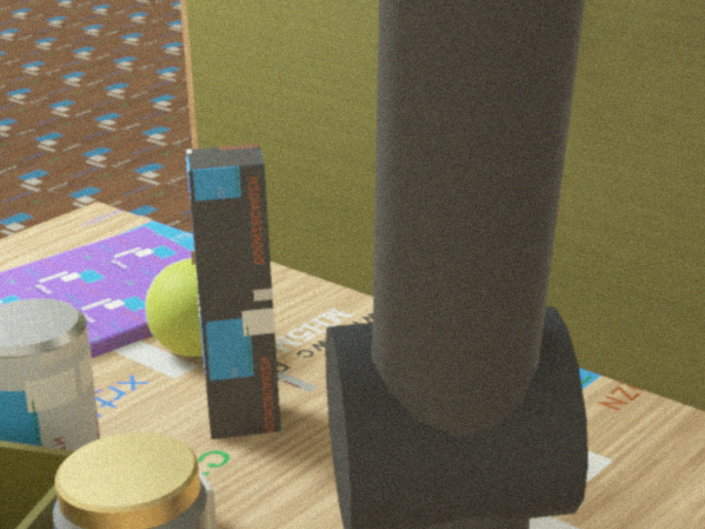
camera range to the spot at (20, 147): 416.7cm
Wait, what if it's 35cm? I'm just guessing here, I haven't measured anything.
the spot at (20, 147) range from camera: 416.7cm
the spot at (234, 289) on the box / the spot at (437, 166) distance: 37.2cm
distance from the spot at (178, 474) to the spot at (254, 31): 66.4cm
